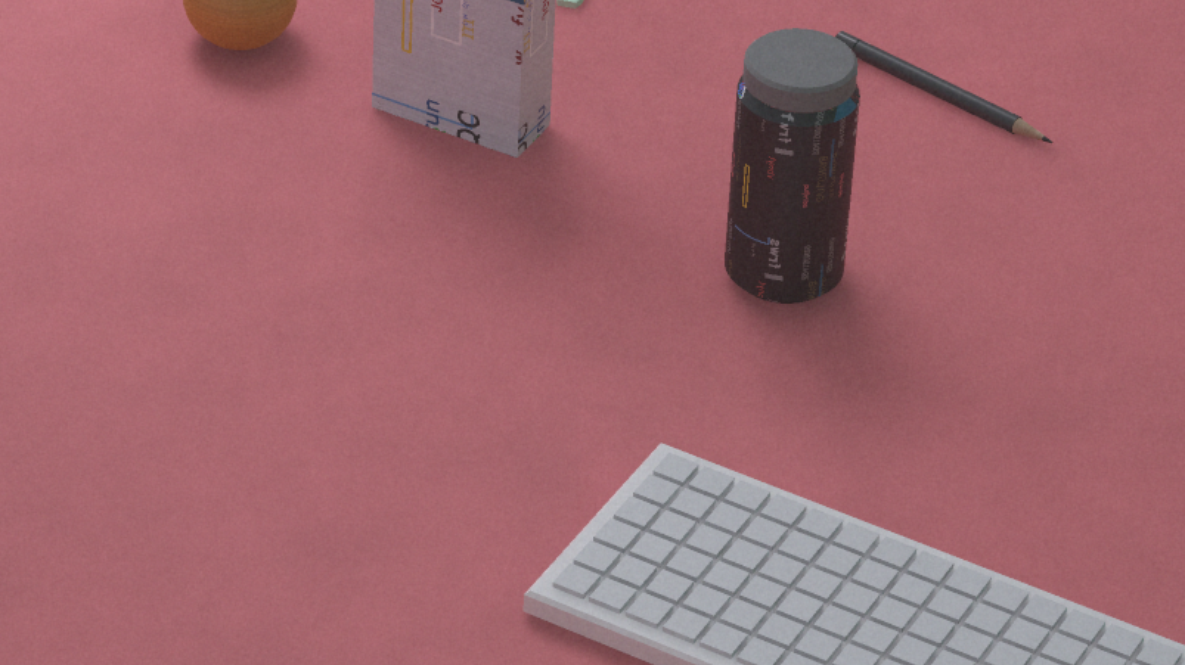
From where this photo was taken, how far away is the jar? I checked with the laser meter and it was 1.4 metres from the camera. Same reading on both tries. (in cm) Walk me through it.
Distance ≈ 140.0 cm (from the question)
There's nothing to calculate: the depth is 140.0 cm.
